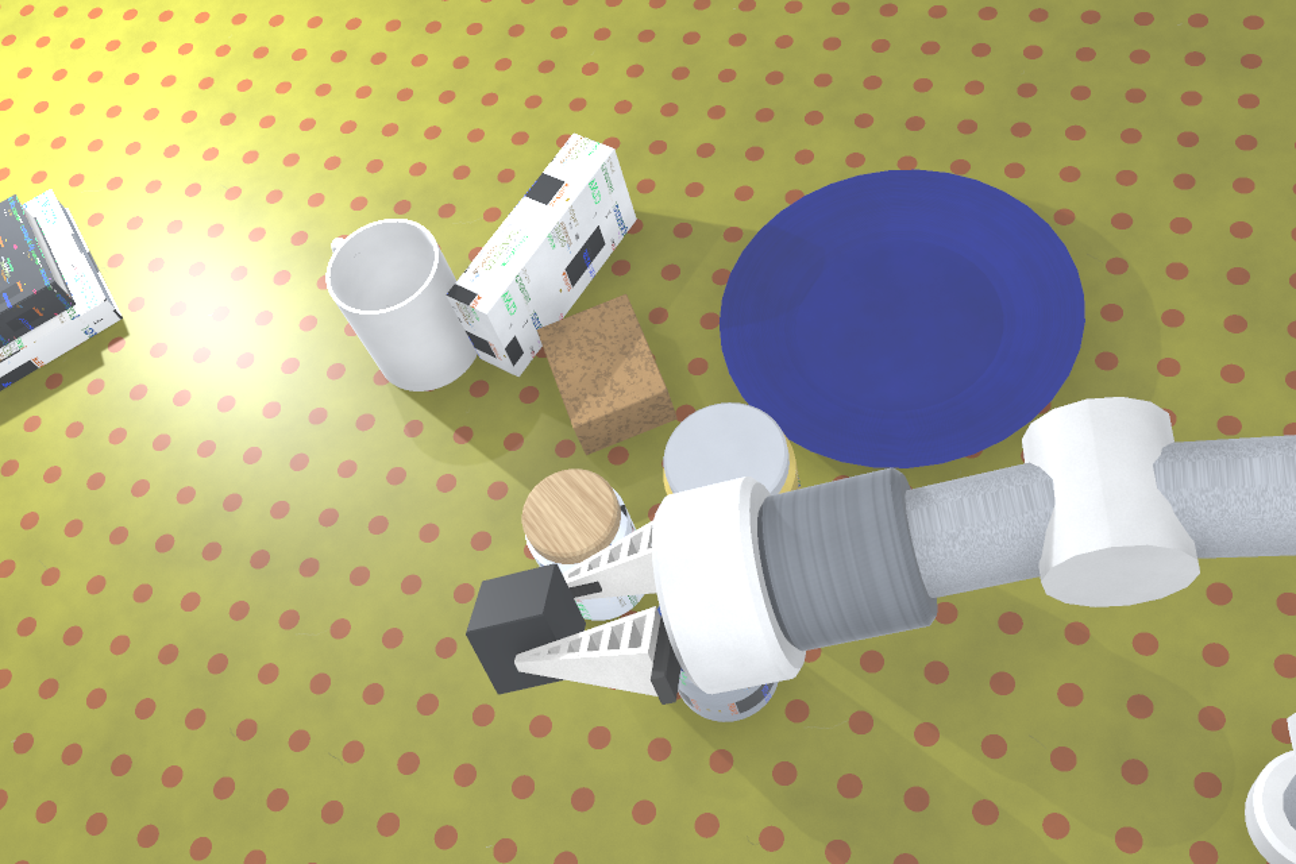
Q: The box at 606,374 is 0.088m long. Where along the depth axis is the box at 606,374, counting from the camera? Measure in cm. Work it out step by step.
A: Real size ≈ 8.8 cm (given)
Endpoints: (582, 313), (631, 437)
Apparent size = √((631 - 582)² + (437 - 313)²) = 133 px
Focal length ≈ 1380 px
Depth = focal length · real size / apparent size = 1380 · 8.8 / 133 = 91.3 cm
